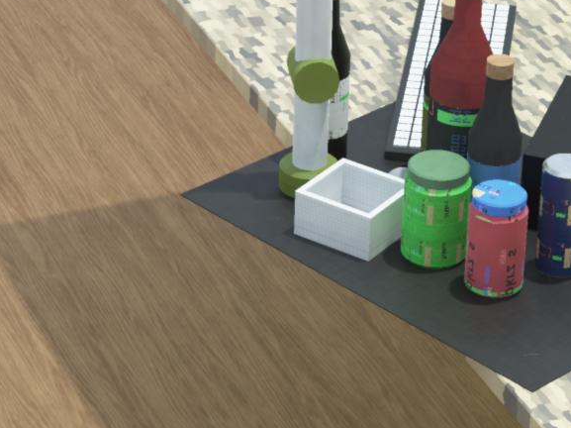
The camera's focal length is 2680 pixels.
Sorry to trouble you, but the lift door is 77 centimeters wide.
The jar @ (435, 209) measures 7 centimeters across.
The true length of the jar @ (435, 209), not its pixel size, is 13 centimeters.
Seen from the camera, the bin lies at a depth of 298 centimeters.
